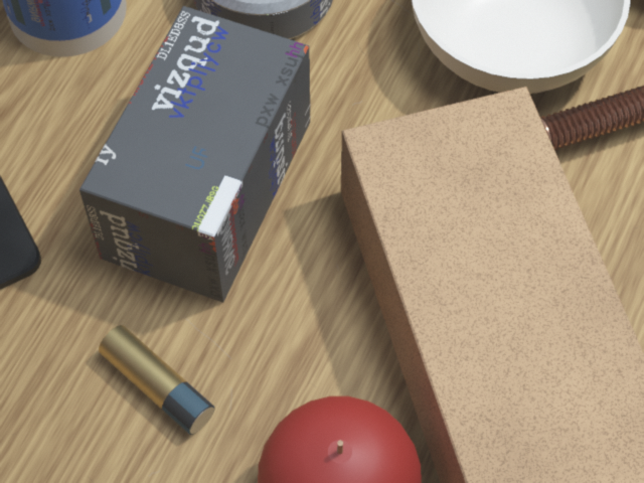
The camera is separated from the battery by 66.1 cm.
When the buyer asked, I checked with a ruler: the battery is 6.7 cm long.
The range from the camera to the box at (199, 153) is 66.5 cm.
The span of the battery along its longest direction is 6.7 cm.
